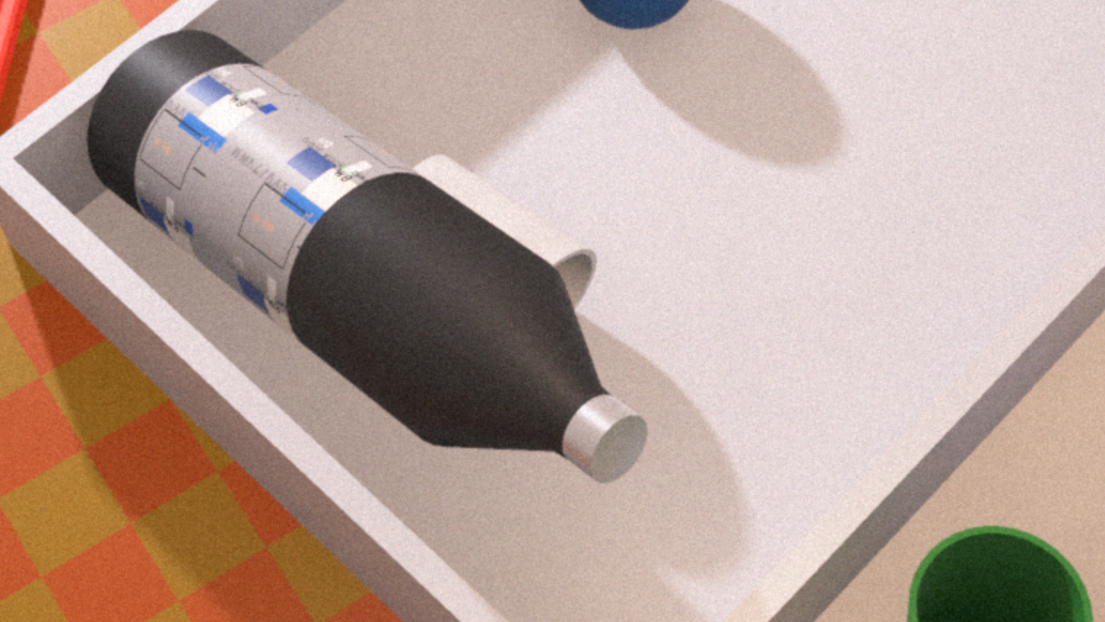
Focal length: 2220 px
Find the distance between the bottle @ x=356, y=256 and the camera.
About 895 millimeters.
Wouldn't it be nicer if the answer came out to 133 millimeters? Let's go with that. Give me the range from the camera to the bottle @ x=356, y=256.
About 895 millimeters.
